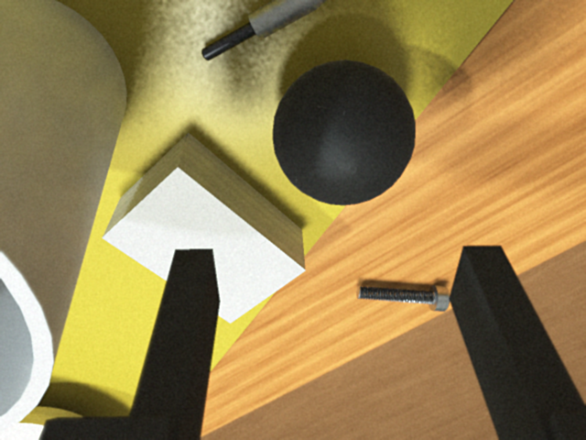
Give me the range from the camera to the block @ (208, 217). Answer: 6.4 inches
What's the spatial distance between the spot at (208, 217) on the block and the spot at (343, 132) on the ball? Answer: 2.3 inches
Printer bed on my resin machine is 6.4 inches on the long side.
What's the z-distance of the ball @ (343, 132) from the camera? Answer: 5 inches
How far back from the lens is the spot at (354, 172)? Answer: 5.2 inches
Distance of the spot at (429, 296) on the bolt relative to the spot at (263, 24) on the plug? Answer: 5.3 inches
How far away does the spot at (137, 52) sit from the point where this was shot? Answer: 6 inches
